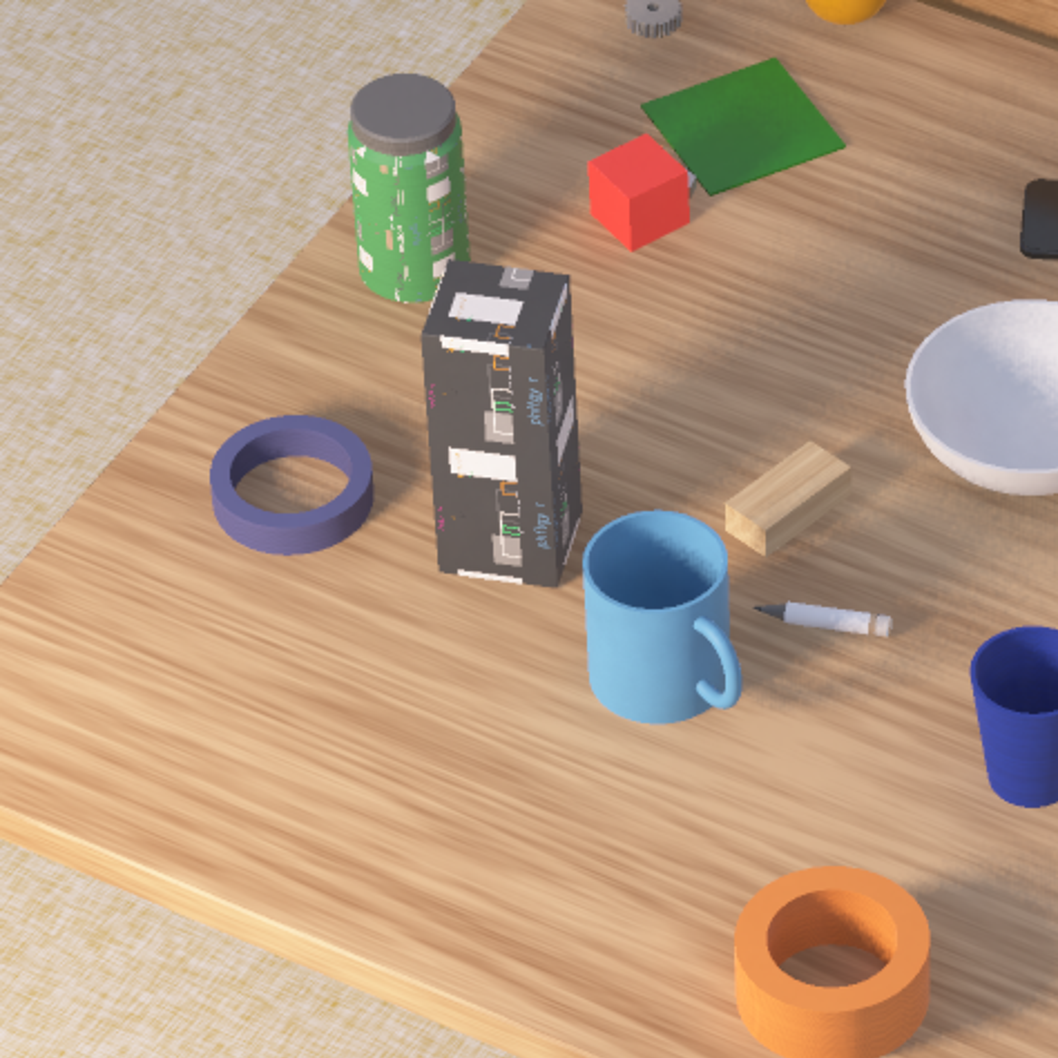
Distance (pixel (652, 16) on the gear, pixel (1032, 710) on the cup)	2.3 feet
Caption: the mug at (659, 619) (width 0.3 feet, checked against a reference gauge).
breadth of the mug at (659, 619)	0.3 feet
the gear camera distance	16 feet
